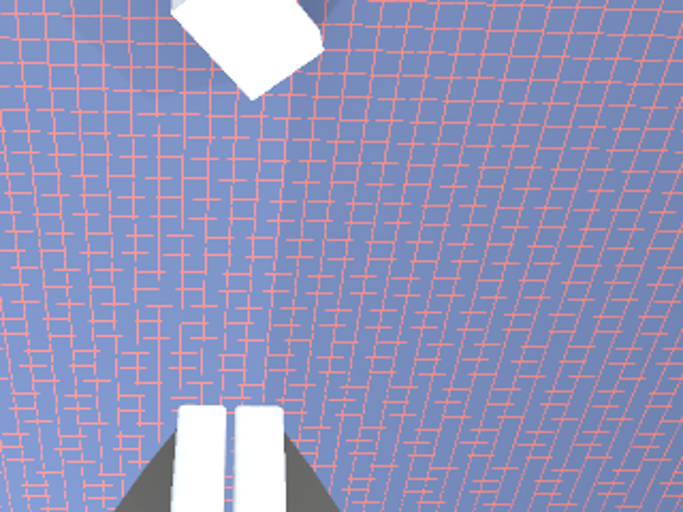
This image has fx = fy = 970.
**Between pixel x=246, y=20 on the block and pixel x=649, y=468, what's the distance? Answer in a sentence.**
I'd say 36.7 cm.

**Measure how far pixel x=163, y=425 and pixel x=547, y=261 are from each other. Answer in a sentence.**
The distance is about 21.6 cm.

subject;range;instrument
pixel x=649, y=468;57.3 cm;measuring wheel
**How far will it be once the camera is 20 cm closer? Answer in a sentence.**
It works out to 37.3 cm.

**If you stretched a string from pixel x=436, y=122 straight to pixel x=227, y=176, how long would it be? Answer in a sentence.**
It comes to 9.1 cm.

